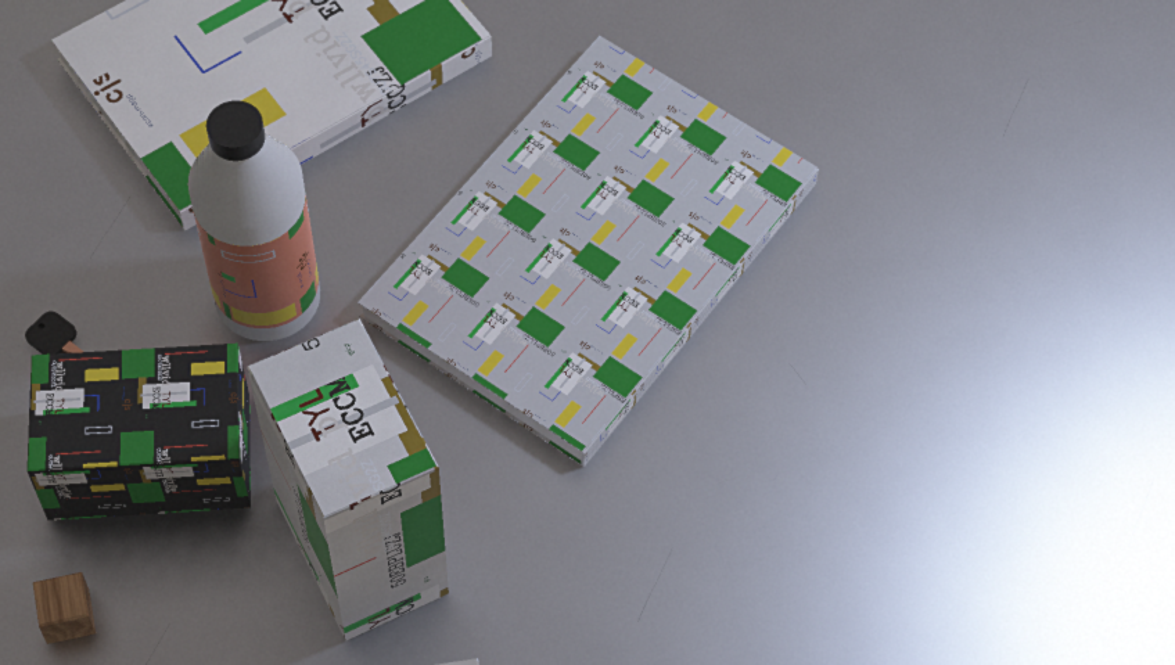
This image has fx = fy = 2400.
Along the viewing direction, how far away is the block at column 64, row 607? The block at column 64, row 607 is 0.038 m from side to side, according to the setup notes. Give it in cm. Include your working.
Real size = 3.8 cm (as stated)
Edges: (37, 613), (90, 602)
Size in the image = √((90 − 37)² + (613 − 602)²) = 54 px
Distance = focal length × real size / size in the image = 2400 × 3.8 / 54 = 168.9 cm
